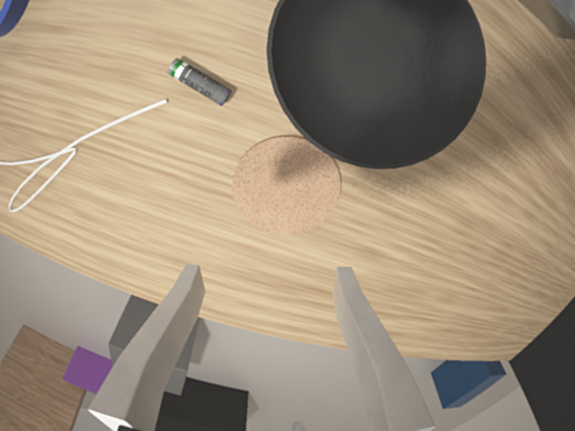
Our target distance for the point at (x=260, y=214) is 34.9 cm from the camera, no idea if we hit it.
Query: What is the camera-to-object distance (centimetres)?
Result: 25.3 cm
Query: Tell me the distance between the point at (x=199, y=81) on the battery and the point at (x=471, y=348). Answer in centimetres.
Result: 56.8 cm
